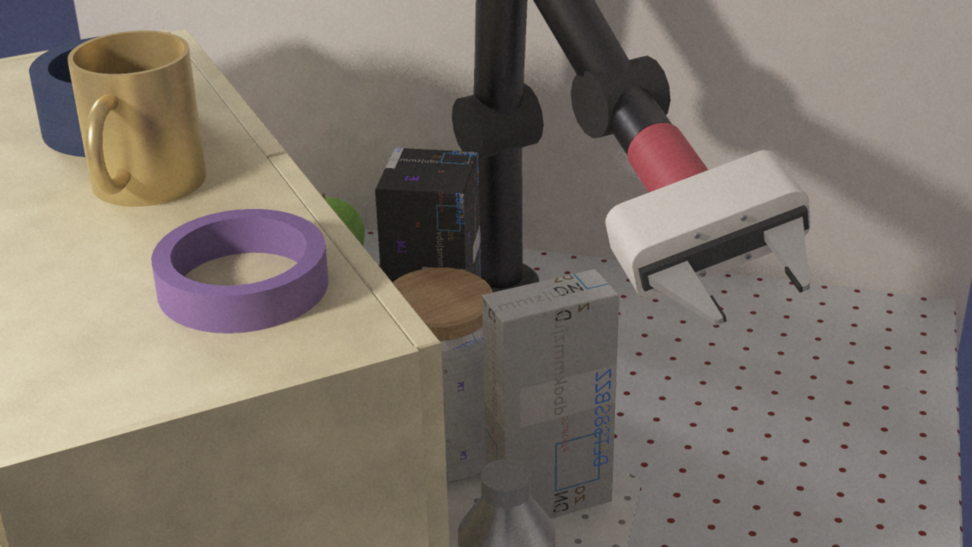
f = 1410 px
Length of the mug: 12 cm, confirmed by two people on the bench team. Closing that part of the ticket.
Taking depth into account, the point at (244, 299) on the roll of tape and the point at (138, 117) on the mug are 18 cm apart.
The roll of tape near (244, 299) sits 78.3 cm from the camera.
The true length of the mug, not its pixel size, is 12 cm.
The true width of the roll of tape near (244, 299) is 9.8 cm.
